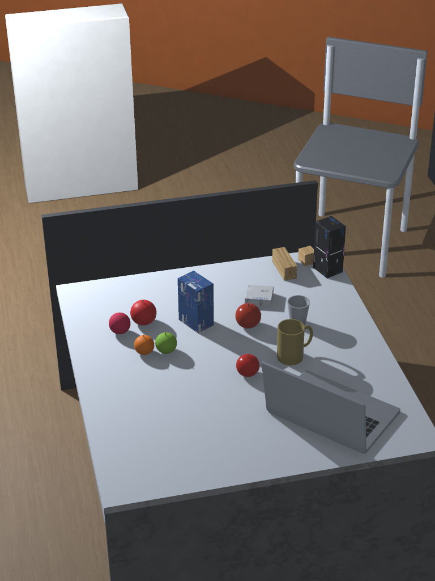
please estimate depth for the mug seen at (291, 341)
3.36 m
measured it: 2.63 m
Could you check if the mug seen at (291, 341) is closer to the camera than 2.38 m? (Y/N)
N
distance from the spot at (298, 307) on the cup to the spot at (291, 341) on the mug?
0.14 m
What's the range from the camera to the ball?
2.74 m
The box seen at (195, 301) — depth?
2.72 m
